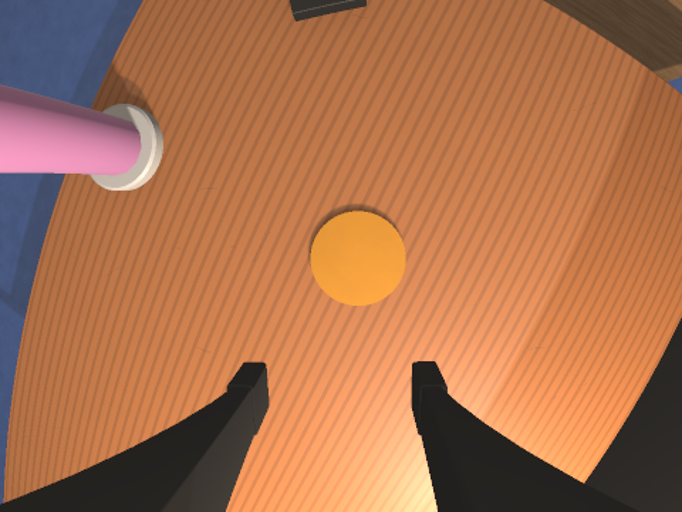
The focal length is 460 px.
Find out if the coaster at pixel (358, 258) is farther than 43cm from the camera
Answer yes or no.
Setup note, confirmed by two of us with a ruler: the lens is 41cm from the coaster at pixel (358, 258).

No

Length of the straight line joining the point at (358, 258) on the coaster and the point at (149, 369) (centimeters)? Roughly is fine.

25

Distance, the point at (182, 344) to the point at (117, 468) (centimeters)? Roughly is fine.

39

